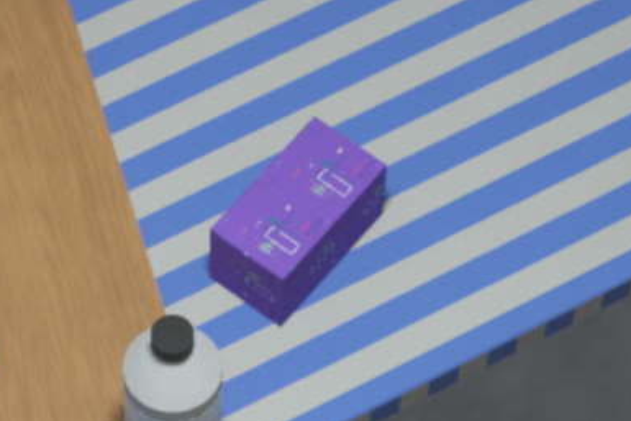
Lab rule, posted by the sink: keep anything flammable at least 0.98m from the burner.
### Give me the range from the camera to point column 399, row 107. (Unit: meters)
roughly 2.73m

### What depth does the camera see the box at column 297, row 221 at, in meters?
roughly 2.59m

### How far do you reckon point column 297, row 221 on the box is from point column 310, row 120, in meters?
roughly 0.09m

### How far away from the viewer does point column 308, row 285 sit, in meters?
roughly 2.63m

